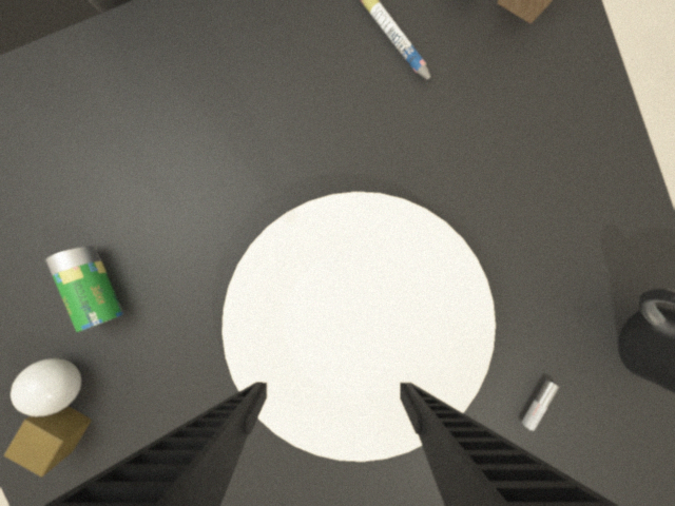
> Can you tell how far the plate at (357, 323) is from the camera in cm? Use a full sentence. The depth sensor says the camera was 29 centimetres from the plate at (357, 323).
Along the camera's viewing axis, the plate at (357, 323) is 29 centimetres out.
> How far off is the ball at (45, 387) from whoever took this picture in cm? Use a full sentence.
The distance from the camera to the ball at (45, 387) is 25.6 centimetres.
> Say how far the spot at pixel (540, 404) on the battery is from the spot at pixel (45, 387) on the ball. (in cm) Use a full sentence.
Going straight from the spot at pixel (540, 404) on the battery to the spot at pixel (45, 387) on the ball covers 39.3 centimetres.
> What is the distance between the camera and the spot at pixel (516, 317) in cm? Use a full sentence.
Measured from the camera, the spot at pixel (516, 317) is 29.5 centimetres away.
